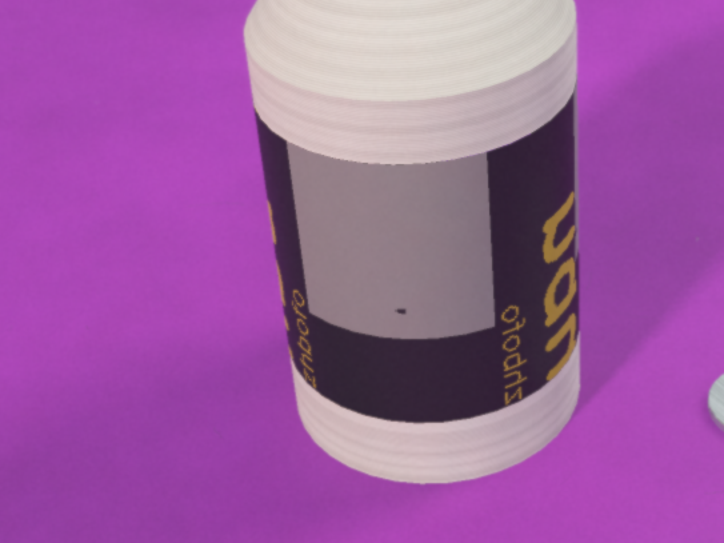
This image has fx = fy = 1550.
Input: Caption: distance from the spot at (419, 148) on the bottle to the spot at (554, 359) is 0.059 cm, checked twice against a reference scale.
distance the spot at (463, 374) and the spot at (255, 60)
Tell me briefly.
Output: Roughly 0.067 m in a straight line.
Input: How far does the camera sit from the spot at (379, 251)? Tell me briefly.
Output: Close to 0.26 m.
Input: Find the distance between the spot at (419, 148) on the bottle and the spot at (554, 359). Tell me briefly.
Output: That 0.059 cm doesn't fit this picture. I'd estimate 0.059 m.
